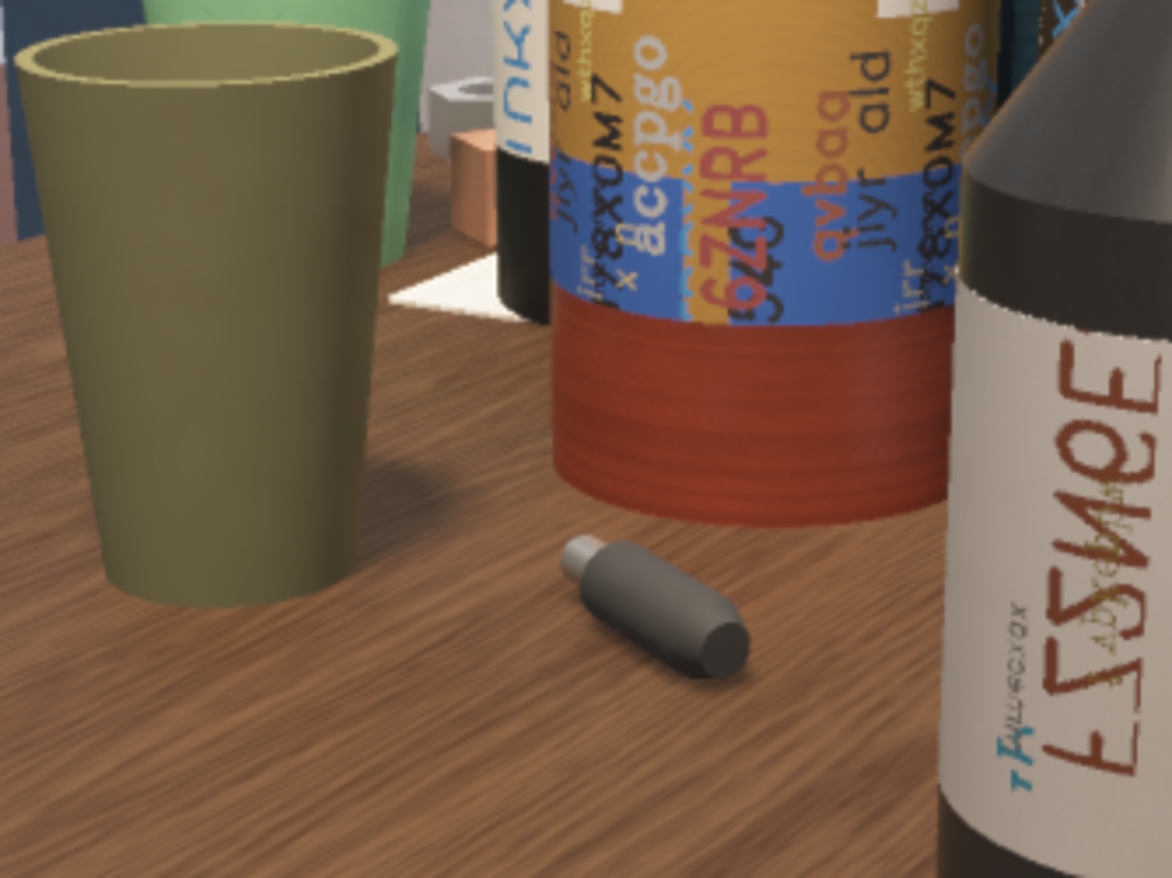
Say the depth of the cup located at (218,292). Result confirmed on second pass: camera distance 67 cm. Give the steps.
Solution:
Depth ≈ 67.0 cm, as given
So the depth is 67.0 cm.
